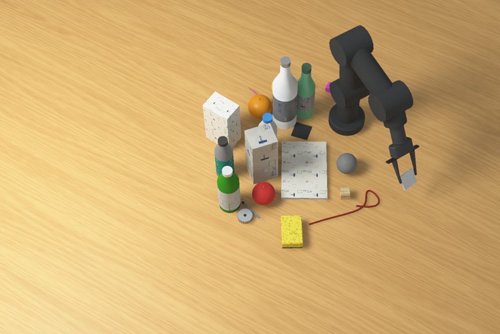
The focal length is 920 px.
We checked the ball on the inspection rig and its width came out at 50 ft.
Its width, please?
About 0.2 ft, going by the photo. Is 50 ft a typo?
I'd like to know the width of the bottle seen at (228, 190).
approx. 0.2 ft
